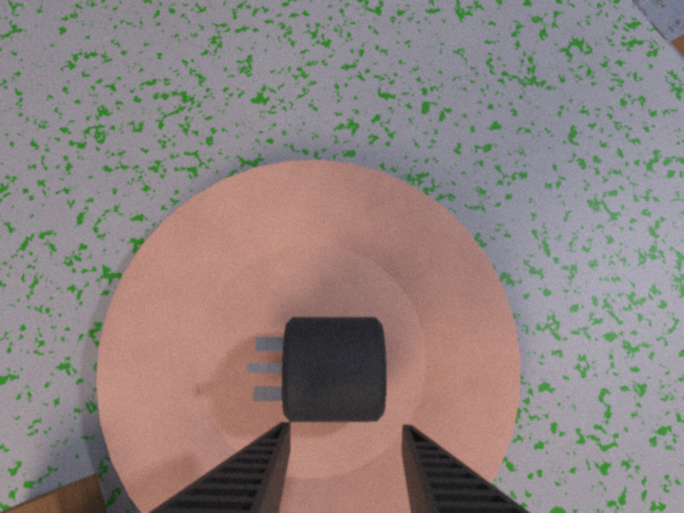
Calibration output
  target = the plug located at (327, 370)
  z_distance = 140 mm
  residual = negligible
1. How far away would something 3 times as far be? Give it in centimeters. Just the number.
42
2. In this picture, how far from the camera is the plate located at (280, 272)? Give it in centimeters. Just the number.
18
